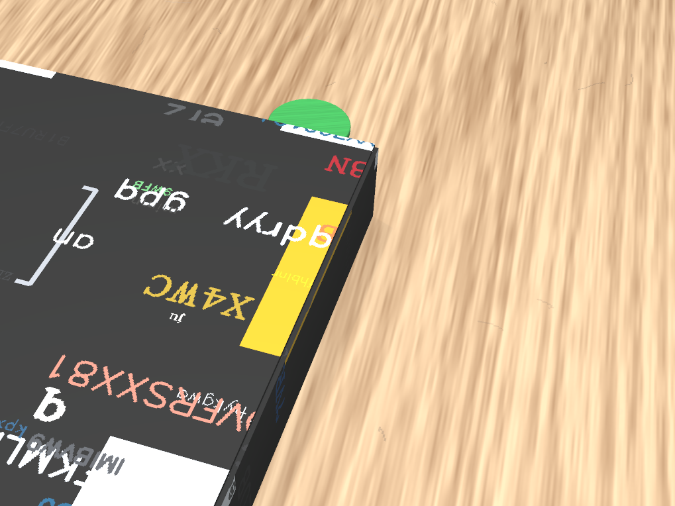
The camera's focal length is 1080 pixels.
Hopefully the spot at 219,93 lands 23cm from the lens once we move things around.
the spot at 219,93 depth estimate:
30.5cm
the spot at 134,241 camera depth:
23cm
